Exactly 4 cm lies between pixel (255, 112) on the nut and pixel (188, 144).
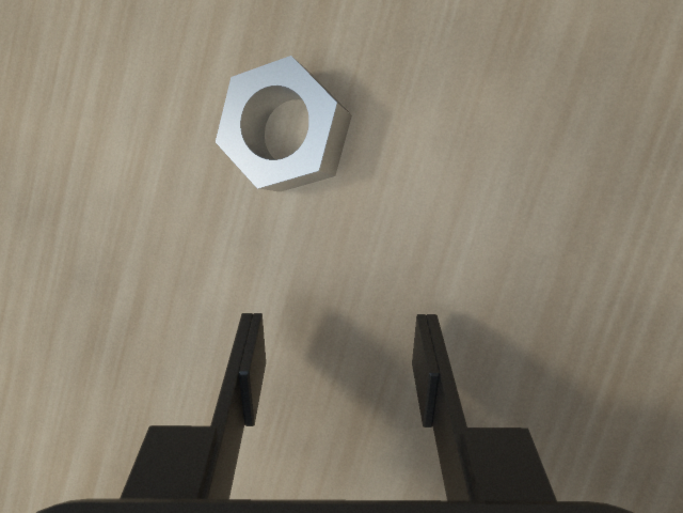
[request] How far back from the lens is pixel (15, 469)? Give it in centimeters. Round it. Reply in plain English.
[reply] The depth is 26 cm.
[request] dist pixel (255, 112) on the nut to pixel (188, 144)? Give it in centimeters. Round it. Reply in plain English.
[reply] It's 4 cm.
